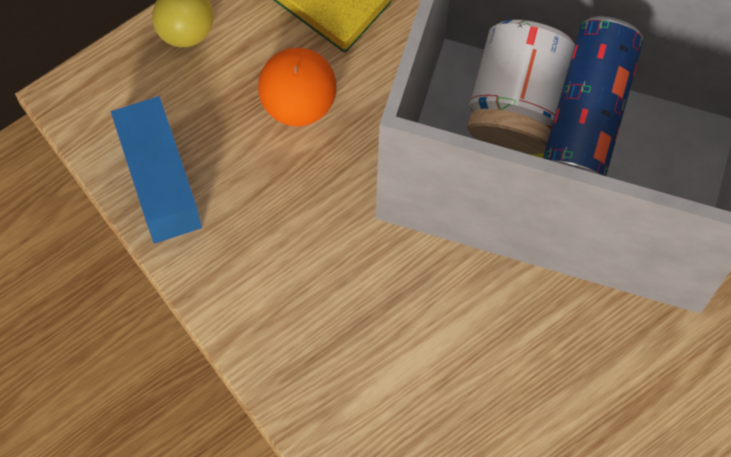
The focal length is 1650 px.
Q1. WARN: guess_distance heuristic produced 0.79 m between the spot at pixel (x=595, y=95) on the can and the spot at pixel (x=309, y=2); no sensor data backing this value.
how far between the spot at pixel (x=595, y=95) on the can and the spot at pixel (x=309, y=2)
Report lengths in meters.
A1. I get 0.33 m.

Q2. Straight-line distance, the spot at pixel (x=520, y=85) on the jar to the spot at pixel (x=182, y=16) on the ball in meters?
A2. Straight line: 0.34 m.

